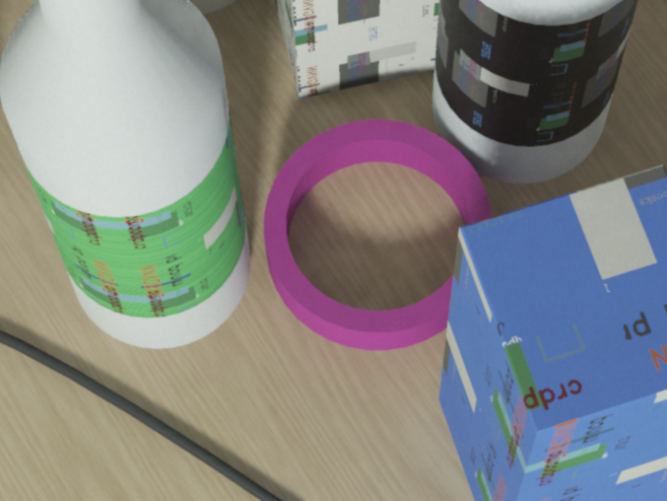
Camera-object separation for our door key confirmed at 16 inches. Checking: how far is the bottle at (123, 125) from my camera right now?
roughly 26.5 inches
